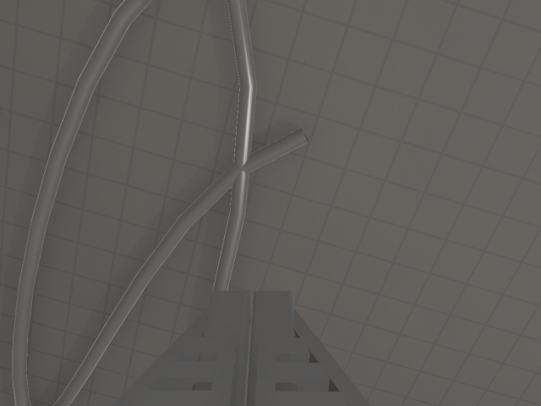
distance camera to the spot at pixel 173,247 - 0.156 metres
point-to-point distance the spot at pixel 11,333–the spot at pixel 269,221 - 0.115 metres
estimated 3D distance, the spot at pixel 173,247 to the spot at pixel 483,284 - 0.108 metres
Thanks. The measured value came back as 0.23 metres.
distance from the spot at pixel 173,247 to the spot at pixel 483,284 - 0.23 metres
